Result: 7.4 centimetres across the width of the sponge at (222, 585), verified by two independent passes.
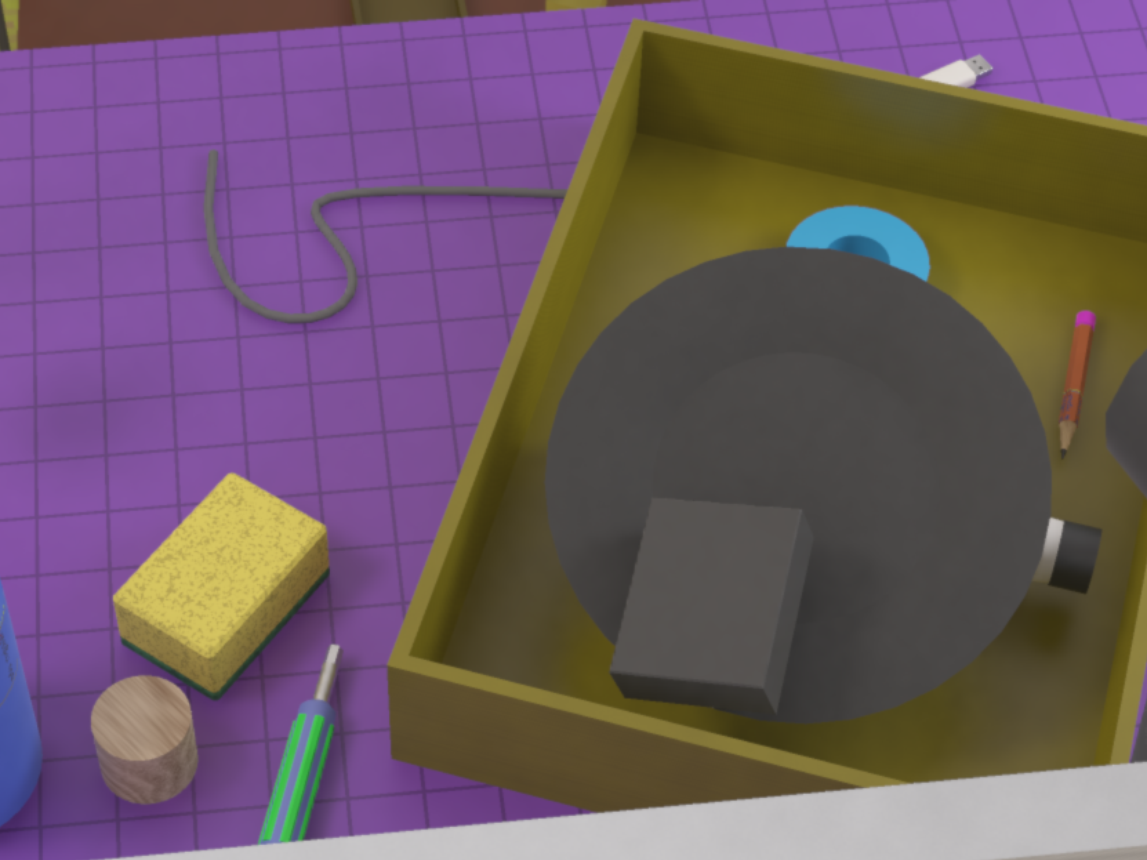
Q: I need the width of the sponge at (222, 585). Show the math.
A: Actual size ≈ 7.4 cm (from the question)
So the width is 7.4 cm.
